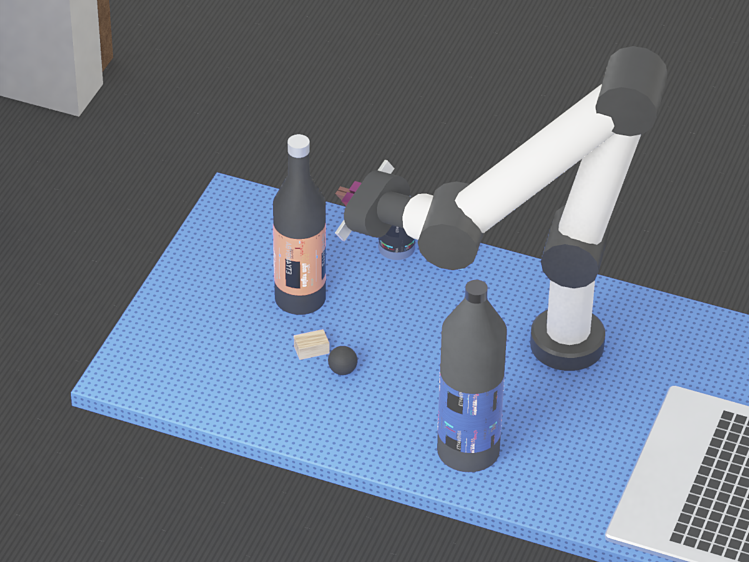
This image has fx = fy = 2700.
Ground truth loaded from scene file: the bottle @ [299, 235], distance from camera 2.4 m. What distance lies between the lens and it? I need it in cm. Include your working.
Depth: about 240.0 cm (as stated)
Answer: 240.0 cm
